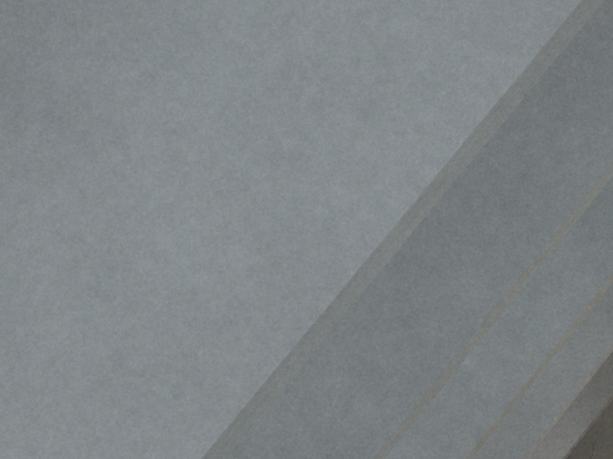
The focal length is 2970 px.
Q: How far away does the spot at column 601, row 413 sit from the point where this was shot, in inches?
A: 38.8
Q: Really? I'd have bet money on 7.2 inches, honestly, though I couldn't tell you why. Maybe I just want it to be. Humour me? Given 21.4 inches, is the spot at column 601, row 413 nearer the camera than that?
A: no
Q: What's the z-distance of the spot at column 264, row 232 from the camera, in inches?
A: 14.4
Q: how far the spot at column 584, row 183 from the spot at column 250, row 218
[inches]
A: 6.7
